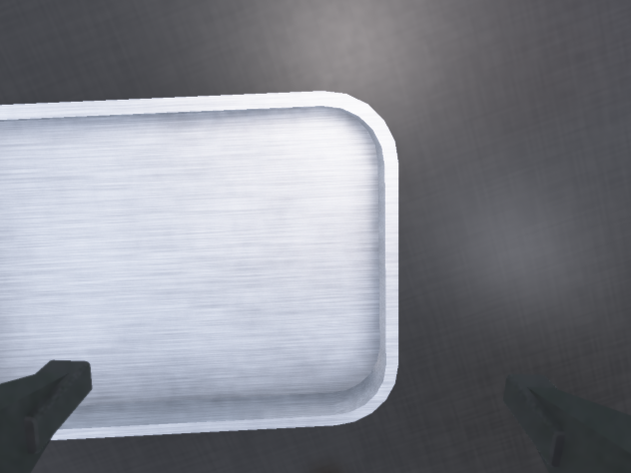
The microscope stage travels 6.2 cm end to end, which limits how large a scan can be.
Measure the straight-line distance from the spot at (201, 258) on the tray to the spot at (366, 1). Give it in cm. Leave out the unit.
14.9

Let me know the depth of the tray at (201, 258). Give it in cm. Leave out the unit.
23.2

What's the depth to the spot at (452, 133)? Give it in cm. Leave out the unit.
22.2

